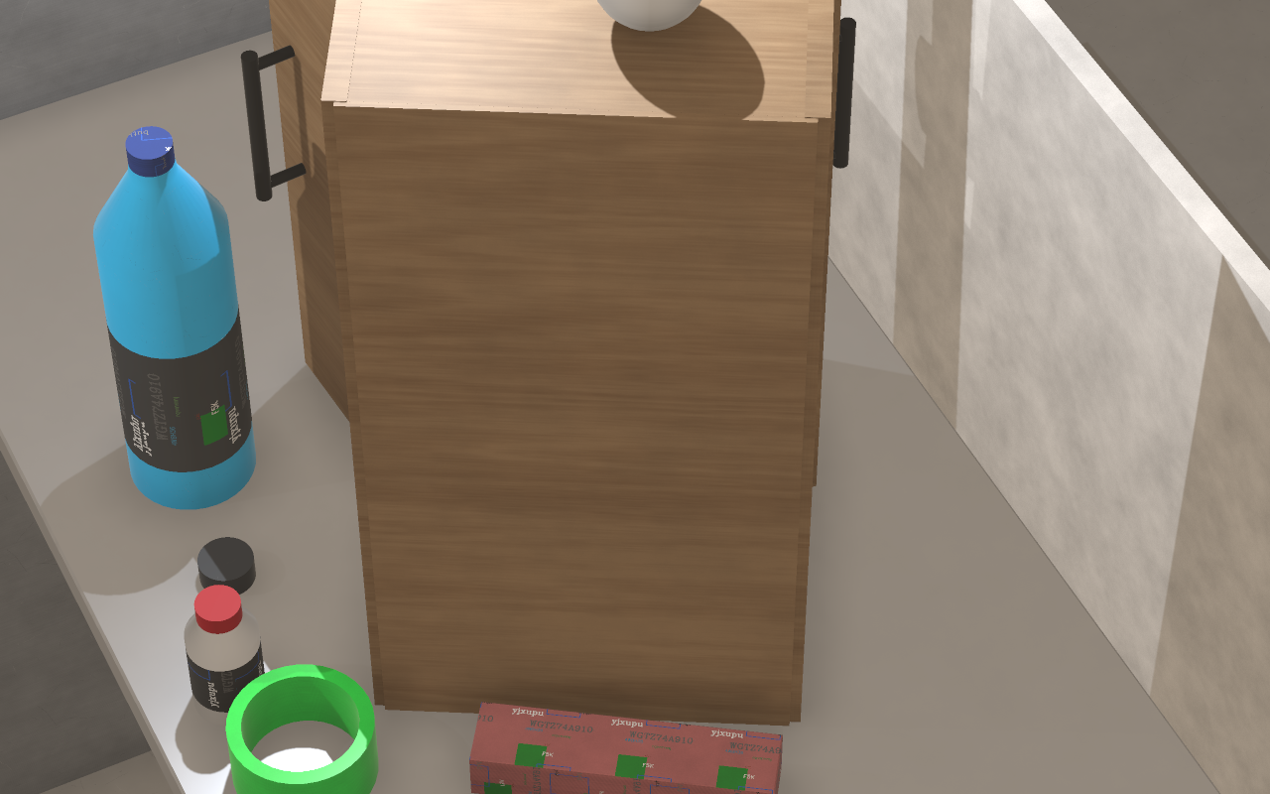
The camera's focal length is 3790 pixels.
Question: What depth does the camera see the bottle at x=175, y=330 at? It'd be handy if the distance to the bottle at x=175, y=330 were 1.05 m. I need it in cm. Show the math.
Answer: True size ≈ 8.7 cm
Opposite edges: (107, 327), (238, 307)
Apparent size = √((238 − 107)² + (327 − 307)²) = 133 px
Depth = focal length × true size / apparent size = 3790 × 8.7 / 133 = 247.9 cm
